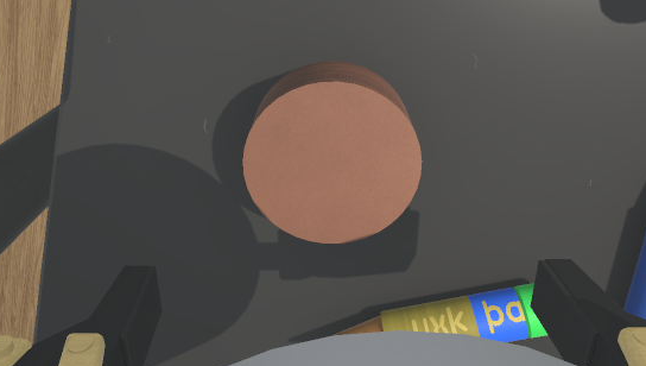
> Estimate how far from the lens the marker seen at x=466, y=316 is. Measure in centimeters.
It's roughly 19 cm from the lens.
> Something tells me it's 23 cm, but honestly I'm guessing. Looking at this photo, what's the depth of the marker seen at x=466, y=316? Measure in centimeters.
It's about 19 cm away.
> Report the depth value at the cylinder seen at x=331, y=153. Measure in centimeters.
Roughly 15.4 cm from the viewpoint.
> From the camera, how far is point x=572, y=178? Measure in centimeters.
I'd estimate 18.2 cm.
